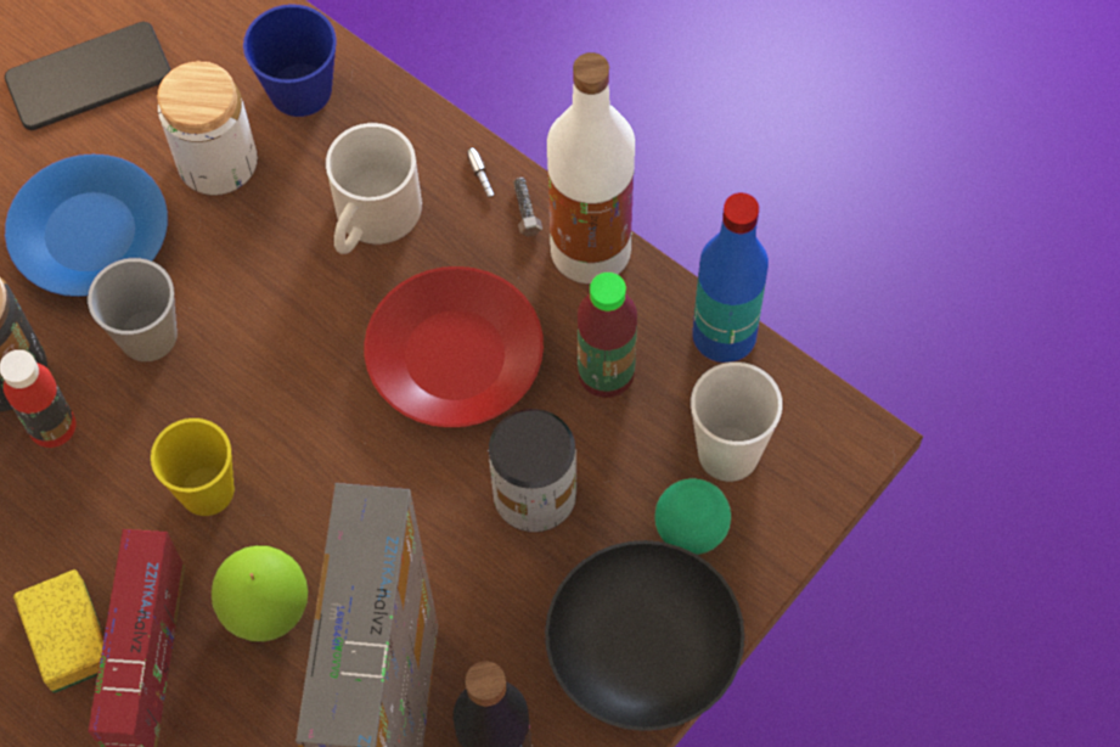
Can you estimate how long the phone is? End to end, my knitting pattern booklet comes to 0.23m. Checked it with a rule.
About 0.15m, I think.
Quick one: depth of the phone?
Roughly 2.03m.
